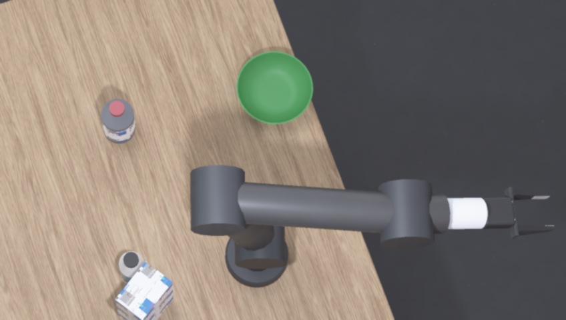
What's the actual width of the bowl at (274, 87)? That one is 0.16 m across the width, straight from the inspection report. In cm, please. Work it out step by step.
Physical size ≈ 16.0 cm (given)
No estimate is needed, so the answer is 16.0 cm.
